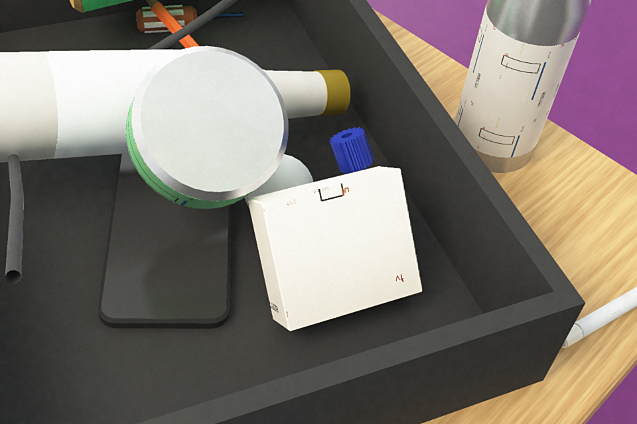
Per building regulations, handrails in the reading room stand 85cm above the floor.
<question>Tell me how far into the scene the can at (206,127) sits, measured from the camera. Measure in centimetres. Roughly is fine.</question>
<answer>46cm.</answer>
